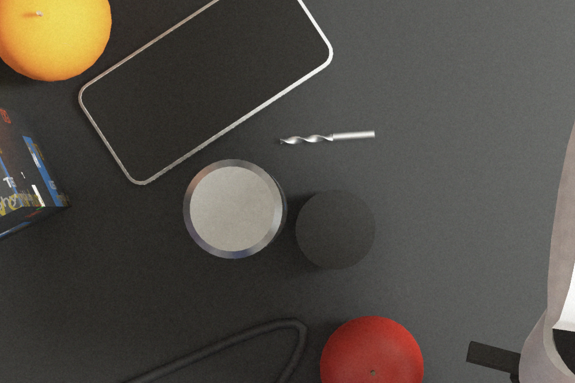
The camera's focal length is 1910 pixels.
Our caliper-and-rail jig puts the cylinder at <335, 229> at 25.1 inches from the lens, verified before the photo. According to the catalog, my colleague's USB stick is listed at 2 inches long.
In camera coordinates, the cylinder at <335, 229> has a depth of 25.1 inches.
